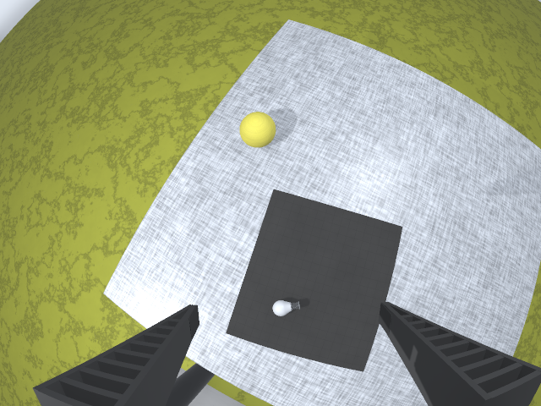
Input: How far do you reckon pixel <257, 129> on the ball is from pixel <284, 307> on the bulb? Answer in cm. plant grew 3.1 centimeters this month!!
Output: About 29.6 centimeters apart.
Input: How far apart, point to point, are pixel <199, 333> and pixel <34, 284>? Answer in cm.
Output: Roughly 140.1 centimeters.
